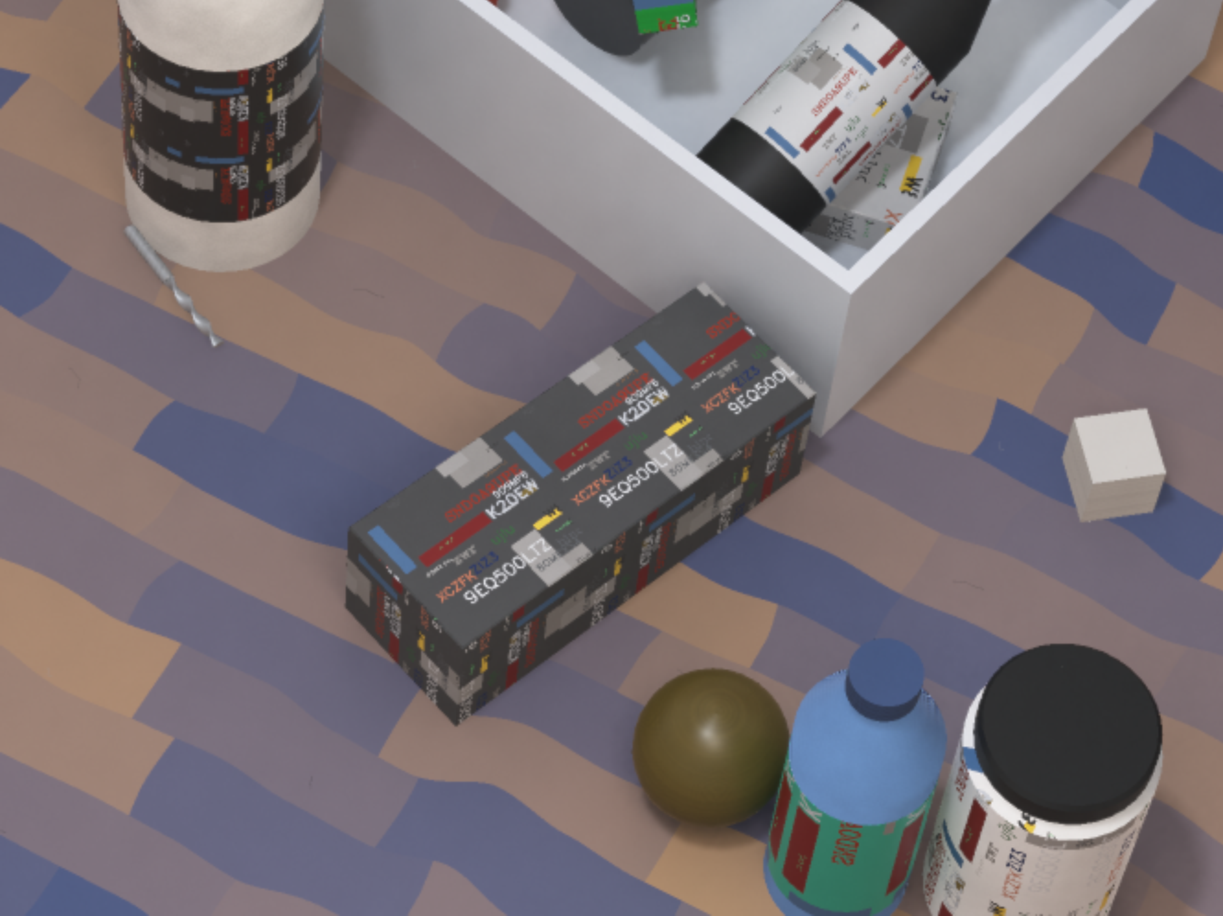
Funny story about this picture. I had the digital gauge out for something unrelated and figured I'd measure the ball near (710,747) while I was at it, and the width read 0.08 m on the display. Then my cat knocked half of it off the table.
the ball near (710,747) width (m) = 0.08
